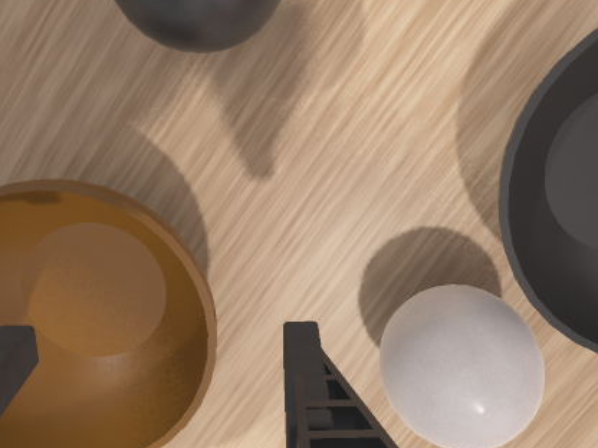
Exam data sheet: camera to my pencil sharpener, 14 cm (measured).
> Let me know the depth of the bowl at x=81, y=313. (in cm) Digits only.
22.3
